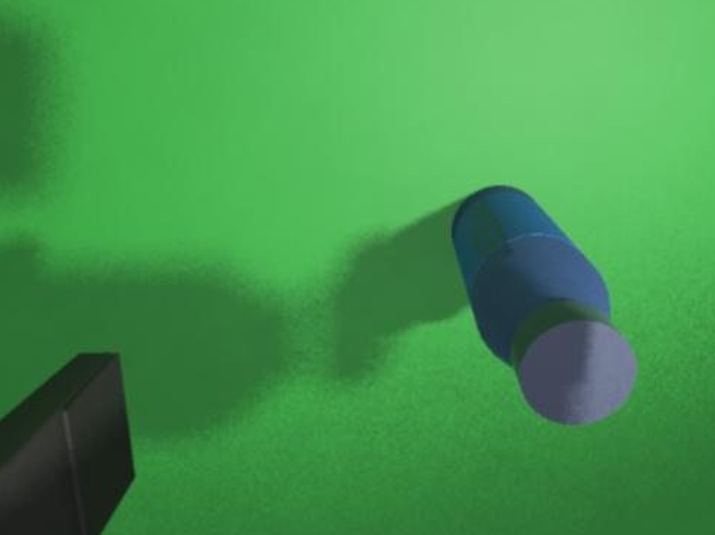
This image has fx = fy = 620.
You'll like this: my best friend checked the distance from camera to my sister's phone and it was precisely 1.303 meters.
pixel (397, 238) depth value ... 0.286 meters
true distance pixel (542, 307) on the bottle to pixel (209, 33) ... 0.184 meters
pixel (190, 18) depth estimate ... 0.259 meters
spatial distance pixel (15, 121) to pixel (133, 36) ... 0.067 meters
